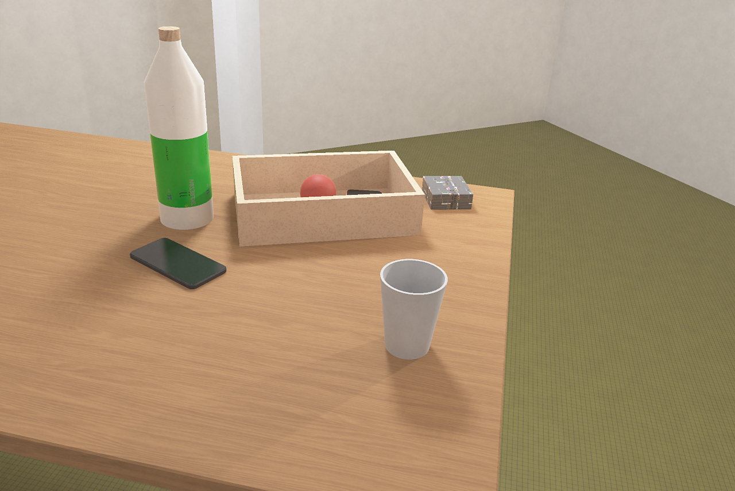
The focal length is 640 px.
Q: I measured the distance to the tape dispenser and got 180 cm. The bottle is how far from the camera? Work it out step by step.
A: Actual size ≈ 8.5 cm
Edges: (150, 130), (206, 125)
Size in the image = √((206 − 150)² + (130 − 125)²) = 56 px
Distance = focal length × actual size ÷ size in the image = 640 × 8.5 ÷ 56 = 97.1 cm
